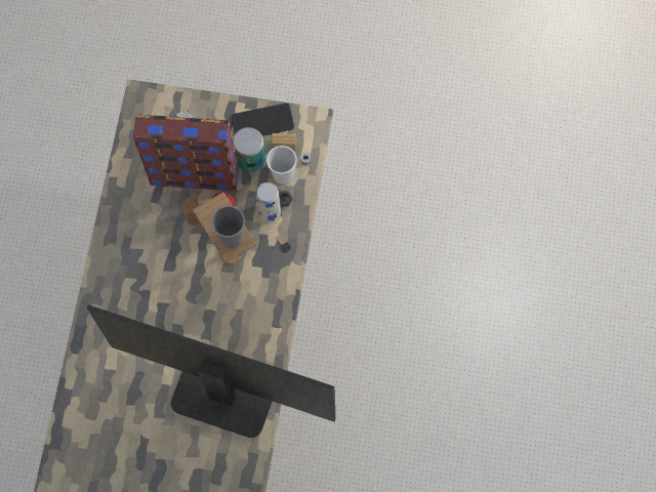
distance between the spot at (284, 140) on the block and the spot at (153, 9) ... 1.05 m.
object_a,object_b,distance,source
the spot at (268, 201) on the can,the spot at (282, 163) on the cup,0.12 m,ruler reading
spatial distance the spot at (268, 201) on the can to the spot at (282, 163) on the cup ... 0.12 m.
